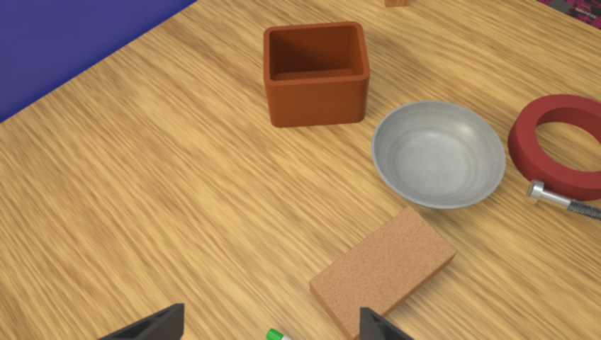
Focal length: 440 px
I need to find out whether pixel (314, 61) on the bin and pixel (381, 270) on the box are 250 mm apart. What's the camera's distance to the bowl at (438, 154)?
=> 438 mm
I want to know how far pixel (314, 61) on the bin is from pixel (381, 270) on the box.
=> 255 mm
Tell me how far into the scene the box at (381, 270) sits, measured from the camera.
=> 351 mm
